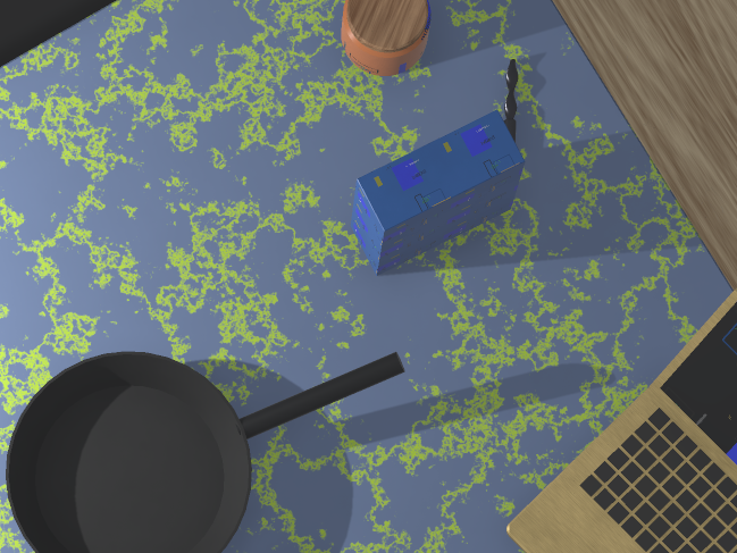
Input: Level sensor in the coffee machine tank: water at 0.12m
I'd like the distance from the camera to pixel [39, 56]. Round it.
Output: 4.5m
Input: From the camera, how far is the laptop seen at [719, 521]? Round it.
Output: 4.4m
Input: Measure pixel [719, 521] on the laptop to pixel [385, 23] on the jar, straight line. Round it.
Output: 0.6m
